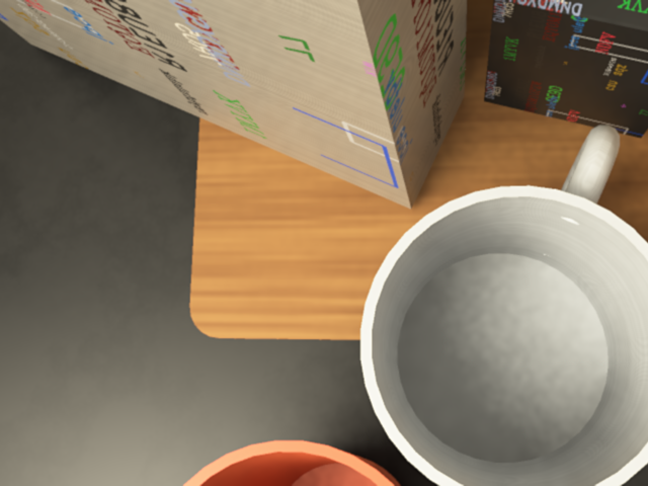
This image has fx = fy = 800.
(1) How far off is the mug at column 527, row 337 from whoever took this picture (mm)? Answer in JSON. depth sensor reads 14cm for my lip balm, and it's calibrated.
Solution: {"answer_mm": 311}
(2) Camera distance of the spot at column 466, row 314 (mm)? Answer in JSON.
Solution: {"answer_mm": 317}
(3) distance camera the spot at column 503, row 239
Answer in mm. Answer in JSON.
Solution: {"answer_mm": 287}
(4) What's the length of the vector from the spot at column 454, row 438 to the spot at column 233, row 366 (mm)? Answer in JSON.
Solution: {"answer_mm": 95}
